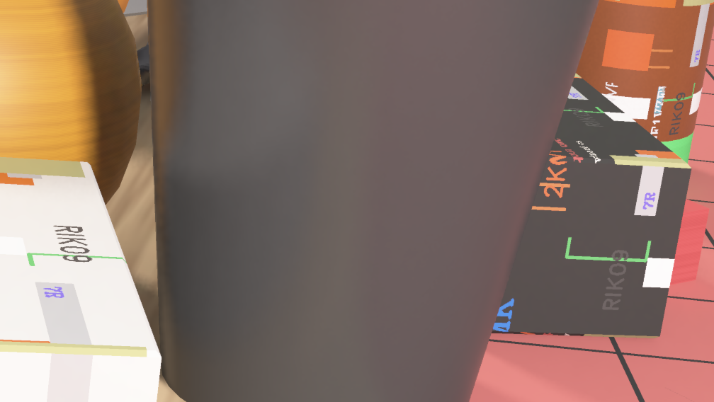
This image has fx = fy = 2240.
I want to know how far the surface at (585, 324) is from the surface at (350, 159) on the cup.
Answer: About 112 mm.
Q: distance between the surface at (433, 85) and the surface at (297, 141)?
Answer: About 25 mm.
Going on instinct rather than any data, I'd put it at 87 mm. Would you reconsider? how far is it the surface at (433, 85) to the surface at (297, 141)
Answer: About 25 mm.
